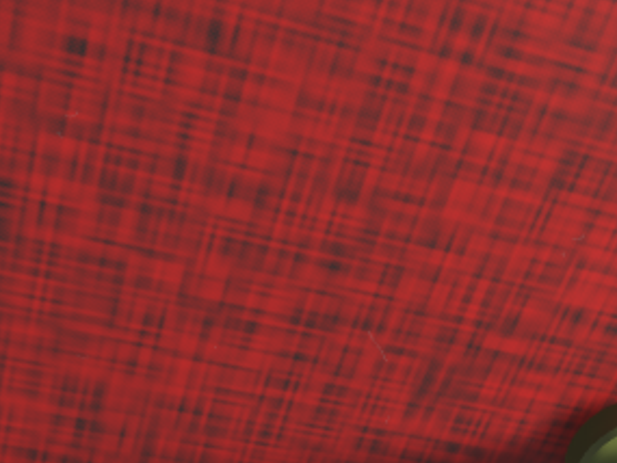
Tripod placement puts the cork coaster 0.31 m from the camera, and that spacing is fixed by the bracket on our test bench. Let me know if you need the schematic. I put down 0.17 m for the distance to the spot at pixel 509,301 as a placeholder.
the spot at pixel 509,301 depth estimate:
0.474 m
